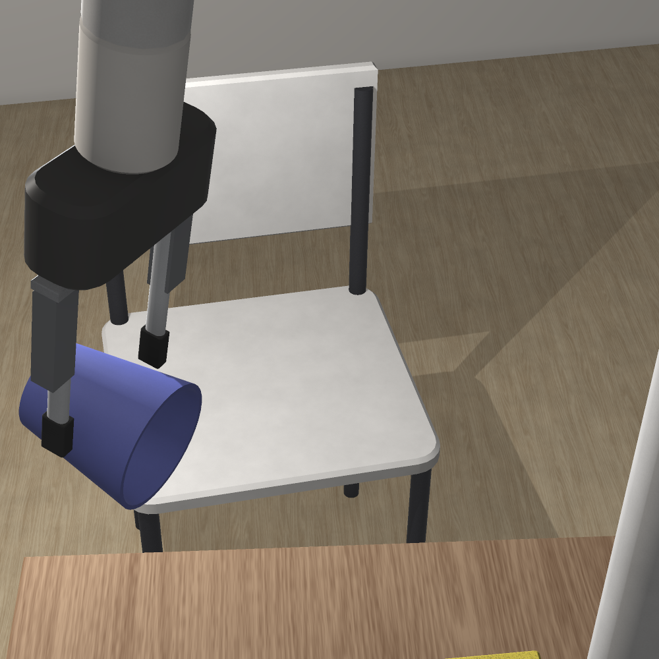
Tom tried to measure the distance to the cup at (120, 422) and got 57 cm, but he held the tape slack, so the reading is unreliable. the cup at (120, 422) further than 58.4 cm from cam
Yep.
